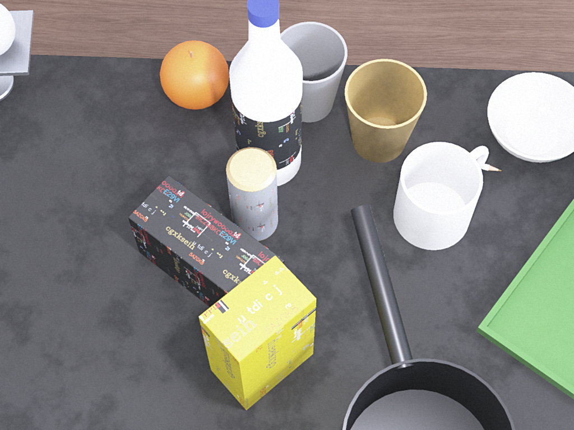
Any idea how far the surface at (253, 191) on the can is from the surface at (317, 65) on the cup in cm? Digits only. 24.9
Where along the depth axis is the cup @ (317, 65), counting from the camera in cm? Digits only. 126.1
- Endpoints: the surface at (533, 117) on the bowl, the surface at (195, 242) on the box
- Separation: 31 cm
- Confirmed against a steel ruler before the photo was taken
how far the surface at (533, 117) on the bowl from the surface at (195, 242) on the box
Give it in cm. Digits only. 31
